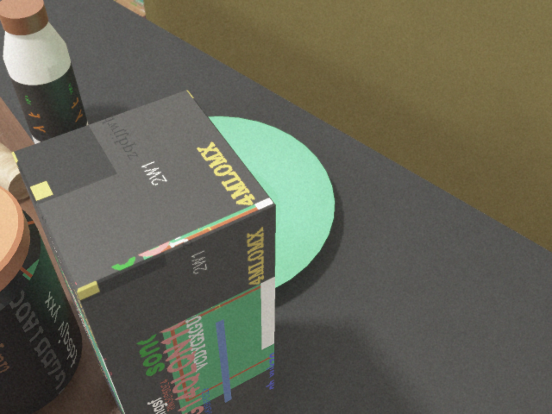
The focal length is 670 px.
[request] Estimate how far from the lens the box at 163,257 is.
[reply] 0.23m
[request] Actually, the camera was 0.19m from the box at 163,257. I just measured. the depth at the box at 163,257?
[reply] 0.19m
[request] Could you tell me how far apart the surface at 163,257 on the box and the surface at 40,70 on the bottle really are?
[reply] 0.23m
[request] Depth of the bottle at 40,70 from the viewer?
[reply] 0.38m
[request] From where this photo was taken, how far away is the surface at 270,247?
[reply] 0.22m
